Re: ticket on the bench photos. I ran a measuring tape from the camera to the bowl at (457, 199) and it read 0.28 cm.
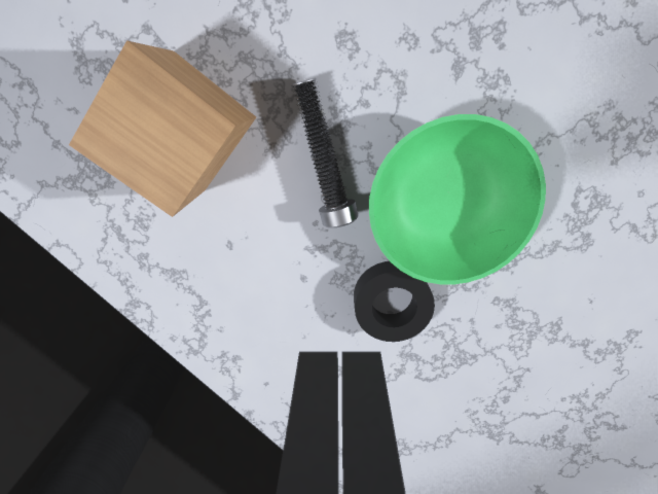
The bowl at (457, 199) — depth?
About 0.28 metres, going by the photo. Is 0.28 cm a typo?
